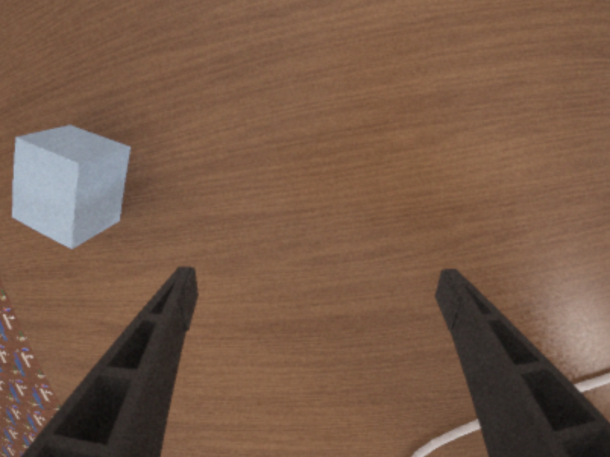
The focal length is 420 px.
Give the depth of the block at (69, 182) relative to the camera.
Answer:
162mm
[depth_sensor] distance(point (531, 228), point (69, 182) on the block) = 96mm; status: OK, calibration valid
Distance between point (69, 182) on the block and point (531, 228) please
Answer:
96mm
